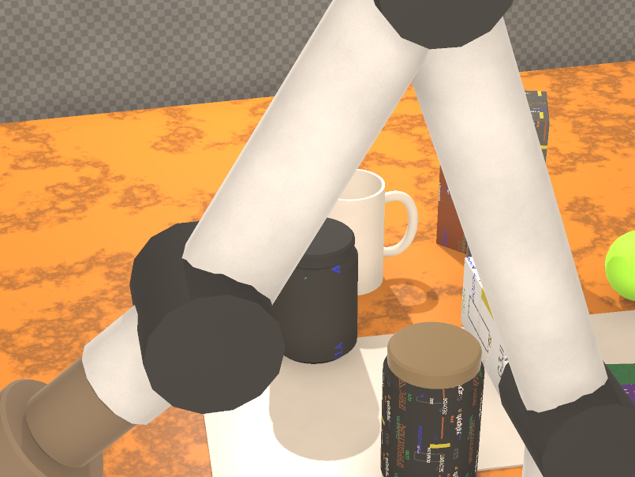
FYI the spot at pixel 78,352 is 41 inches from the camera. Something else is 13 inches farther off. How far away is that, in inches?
54 inches
